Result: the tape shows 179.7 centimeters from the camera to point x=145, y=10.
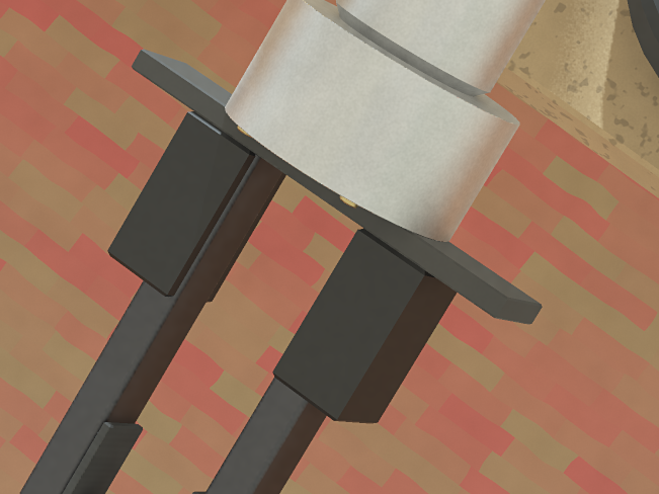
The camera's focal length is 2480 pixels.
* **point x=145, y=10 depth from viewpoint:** 179.7 centimeters
